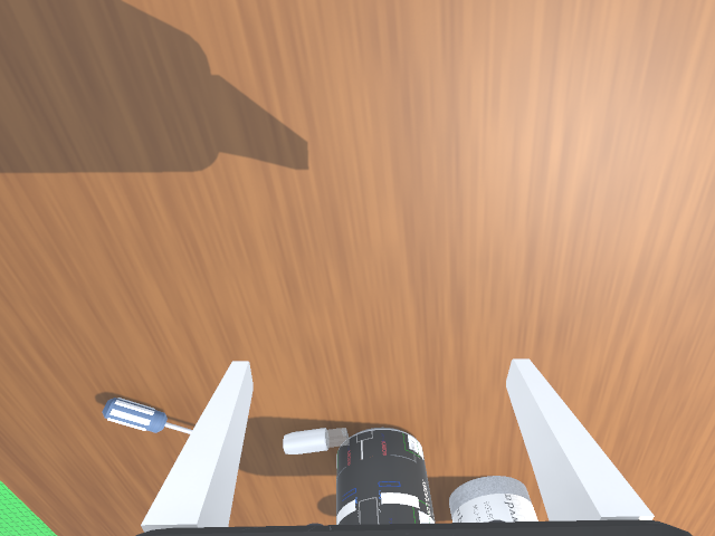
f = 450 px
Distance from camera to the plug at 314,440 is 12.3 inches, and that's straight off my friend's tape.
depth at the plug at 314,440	12.3 inches
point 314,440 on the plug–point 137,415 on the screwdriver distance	4.6 inches
